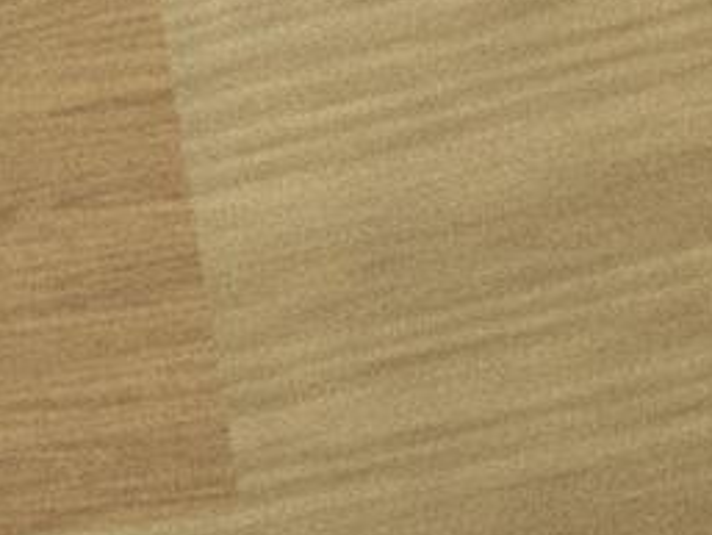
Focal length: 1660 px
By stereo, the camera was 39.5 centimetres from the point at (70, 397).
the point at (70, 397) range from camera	39.5 centimetres
